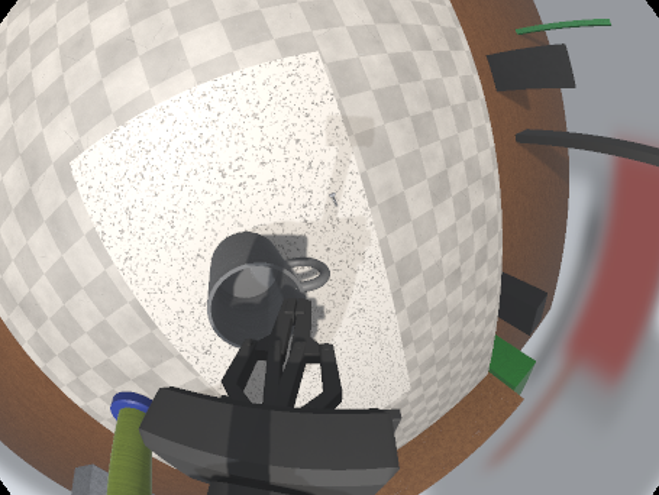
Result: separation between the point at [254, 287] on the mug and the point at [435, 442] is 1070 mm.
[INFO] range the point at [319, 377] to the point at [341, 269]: 244 mm.
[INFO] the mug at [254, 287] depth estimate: 358 mm.
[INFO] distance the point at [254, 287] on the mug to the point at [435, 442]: 1070 mm.
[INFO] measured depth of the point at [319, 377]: 476 mm.
